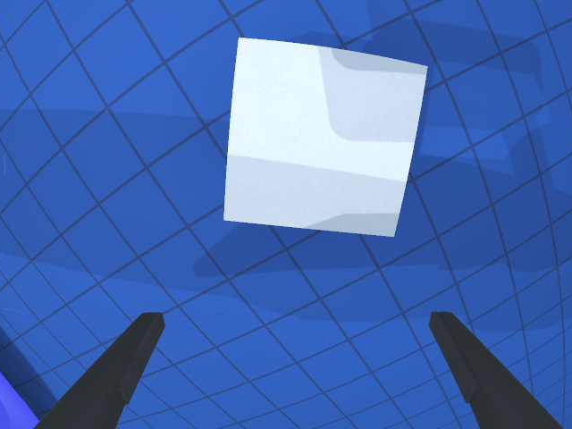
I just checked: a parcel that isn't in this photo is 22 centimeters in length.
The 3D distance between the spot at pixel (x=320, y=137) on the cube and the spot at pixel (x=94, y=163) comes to 8.4 centimeters.
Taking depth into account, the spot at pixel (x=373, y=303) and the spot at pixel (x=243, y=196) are 8 centimeters apart.
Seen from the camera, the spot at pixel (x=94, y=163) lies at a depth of 11.1 centimeters.
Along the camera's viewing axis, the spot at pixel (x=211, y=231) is 12.1 centimeters out.
